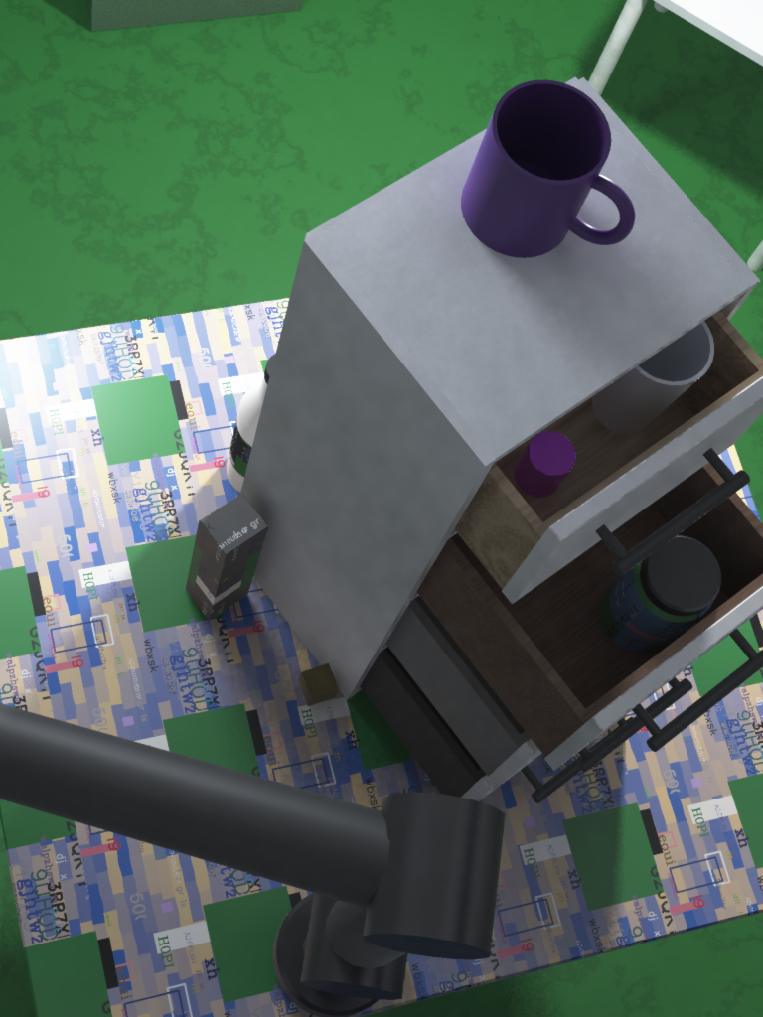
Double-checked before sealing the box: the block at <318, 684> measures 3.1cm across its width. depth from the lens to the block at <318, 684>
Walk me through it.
Physical size ≈ 3.1 cm (your figure)
Edge pixels: (302, 690), (334, 678)
Size in the image = sqrt((334 - 302)^2 + (690 - 678)^2) = 34 px
Focal length ≈ 1660 px
Distance = focal length * physical size / size in the image = 1660 * 3.1 / 34 = 151.4 cm
